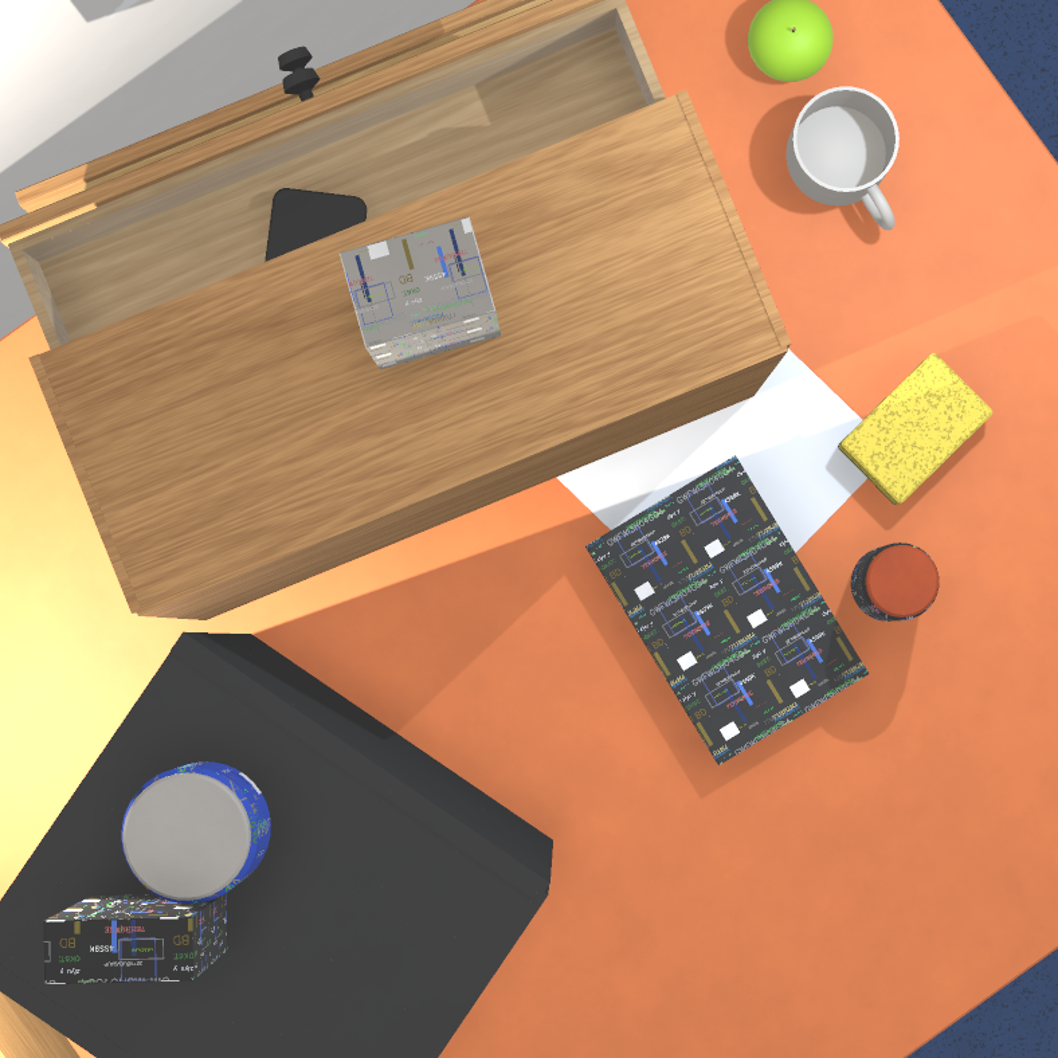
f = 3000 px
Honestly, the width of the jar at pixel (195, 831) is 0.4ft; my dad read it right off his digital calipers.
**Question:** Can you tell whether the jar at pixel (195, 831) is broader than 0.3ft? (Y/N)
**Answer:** Y

